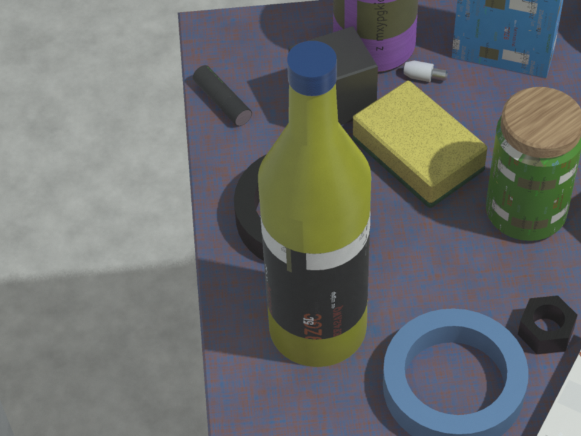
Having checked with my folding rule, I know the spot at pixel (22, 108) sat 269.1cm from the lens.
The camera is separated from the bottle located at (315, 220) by 102.7cm.
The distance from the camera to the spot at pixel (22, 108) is 269.1cm.
